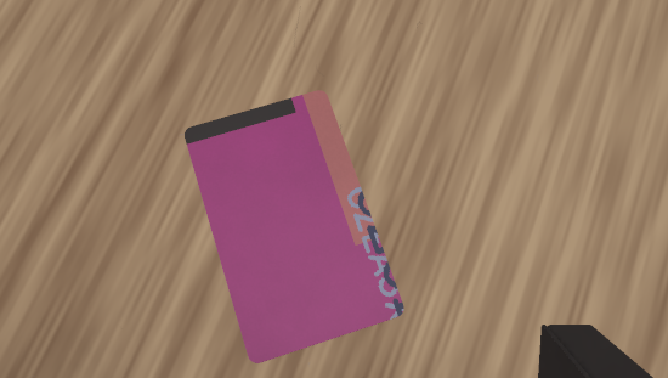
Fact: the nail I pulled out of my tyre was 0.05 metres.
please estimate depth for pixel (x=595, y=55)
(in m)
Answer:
0.248
